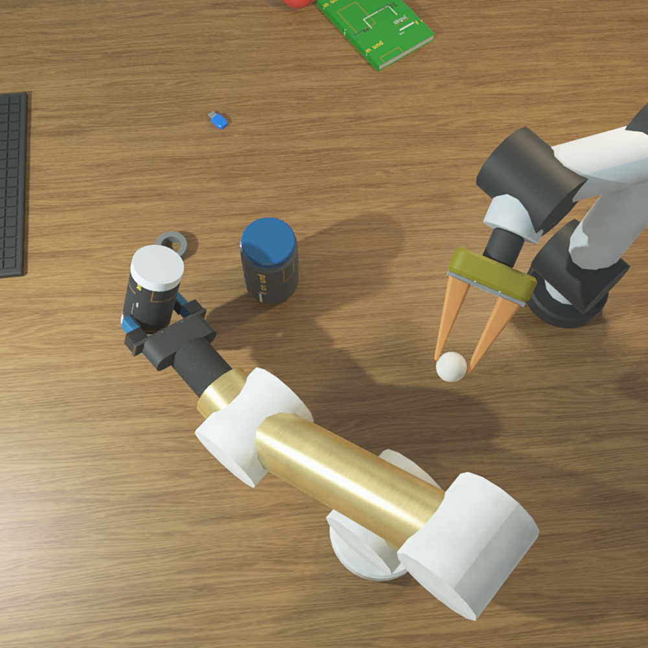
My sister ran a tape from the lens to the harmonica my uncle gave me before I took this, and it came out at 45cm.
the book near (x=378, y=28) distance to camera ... 154cm
